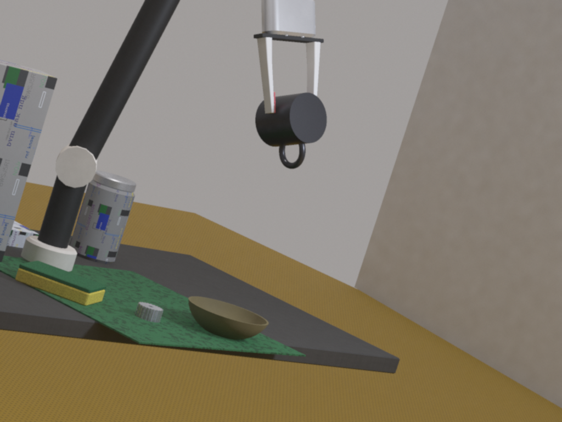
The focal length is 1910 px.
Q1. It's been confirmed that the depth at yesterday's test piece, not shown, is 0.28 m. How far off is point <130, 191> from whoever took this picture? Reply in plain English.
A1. The camera depth at point <130, 191> is 3.12 m.

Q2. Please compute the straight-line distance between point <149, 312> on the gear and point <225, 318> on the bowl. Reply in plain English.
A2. The Euclidean distance from point <149, 312> on the gear to point <225, 318> on the bowl measures 0.11 m.

